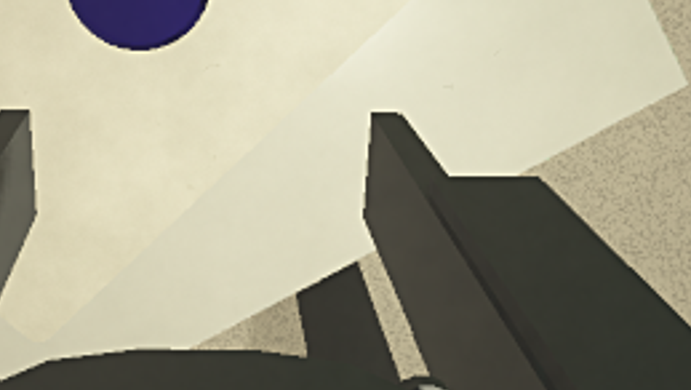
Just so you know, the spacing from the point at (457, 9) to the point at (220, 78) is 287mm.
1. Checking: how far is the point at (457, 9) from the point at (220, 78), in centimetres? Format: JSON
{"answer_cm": 28.7}
